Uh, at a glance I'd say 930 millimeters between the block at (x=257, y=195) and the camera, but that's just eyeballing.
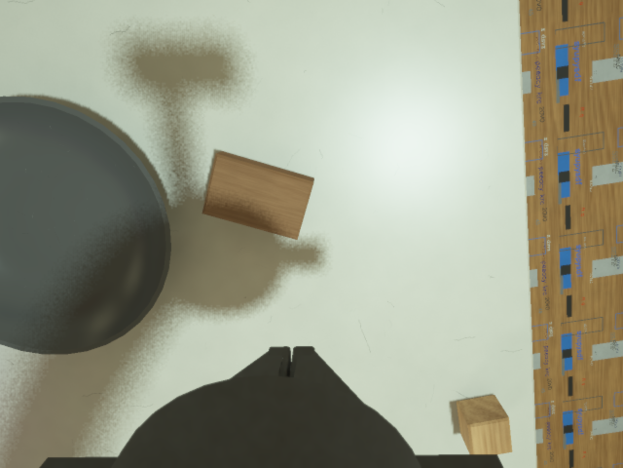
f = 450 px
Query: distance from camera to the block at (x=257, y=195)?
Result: I'd say 263 millimeters.
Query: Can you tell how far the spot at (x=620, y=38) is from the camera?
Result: Approximately 1089 millimeters.
